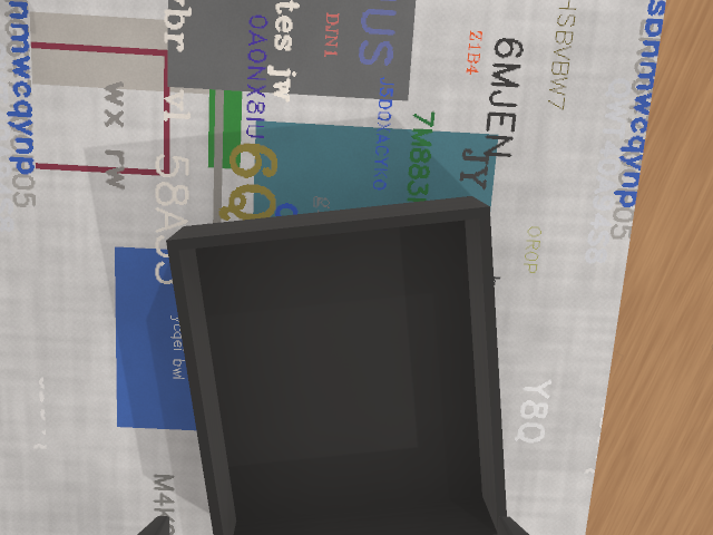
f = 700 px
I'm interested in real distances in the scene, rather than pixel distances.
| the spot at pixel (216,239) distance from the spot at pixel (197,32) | 80 mm. |
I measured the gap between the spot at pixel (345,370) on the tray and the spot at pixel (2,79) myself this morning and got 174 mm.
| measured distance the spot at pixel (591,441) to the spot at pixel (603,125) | 133 mm. |
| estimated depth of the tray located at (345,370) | 287 mm. |
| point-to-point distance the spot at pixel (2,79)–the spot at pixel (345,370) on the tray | 174 mm. |
